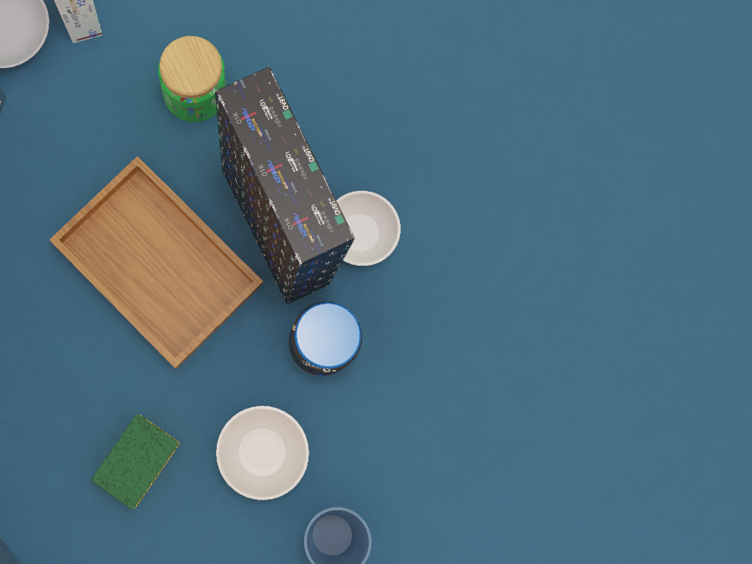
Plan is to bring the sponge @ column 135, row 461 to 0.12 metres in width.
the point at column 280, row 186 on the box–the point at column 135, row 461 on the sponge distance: 0.4 metres
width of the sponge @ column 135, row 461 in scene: 0.06 metres
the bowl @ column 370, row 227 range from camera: 1.26 metres
